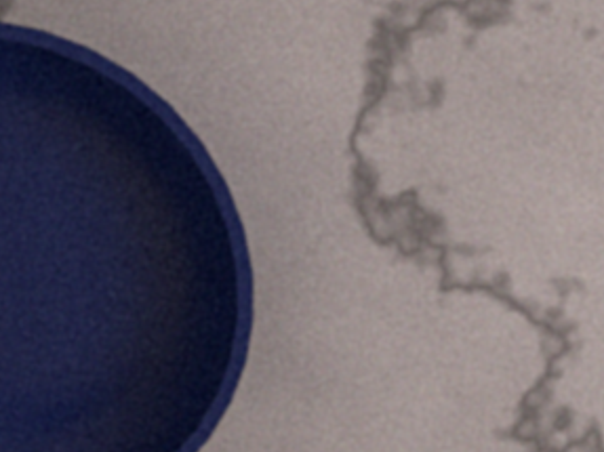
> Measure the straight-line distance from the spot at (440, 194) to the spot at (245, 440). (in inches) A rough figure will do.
~3 in
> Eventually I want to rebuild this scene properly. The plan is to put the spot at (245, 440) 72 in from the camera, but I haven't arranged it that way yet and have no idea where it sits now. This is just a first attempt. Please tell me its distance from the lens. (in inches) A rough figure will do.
~10 in
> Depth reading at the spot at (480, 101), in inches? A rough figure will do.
~9 in
